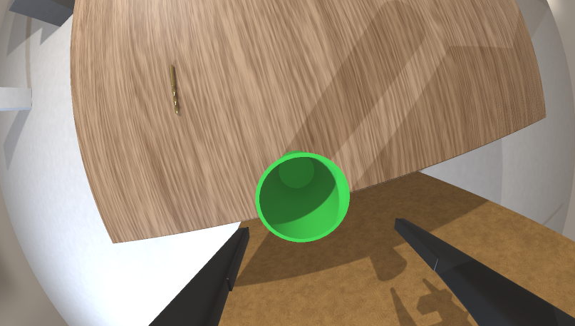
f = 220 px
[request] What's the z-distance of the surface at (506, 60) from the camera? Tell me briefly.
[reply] Close to 9 in.
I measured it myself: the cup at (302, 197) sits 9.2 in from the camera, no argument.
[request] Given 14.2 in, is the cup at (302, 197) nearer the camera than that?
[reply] Yep
